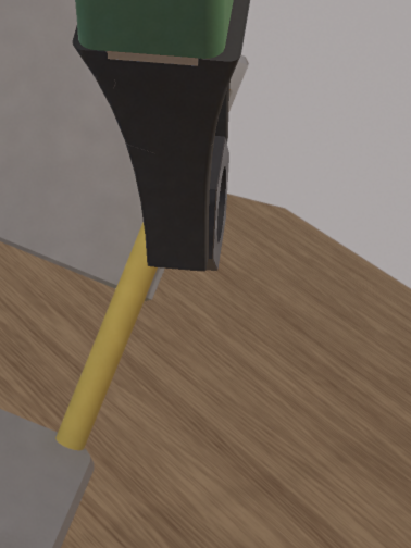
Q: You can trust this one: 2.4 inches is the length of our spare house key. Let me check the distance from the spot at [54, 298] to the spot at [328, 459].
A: ~29.8 inches
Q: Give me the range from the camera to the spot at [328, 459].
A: ~128.6 inches
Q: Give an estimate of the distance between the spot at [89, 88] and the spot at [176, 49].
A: ~43.1 inches
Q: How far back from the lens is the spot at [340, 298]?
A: ~189.3 inches
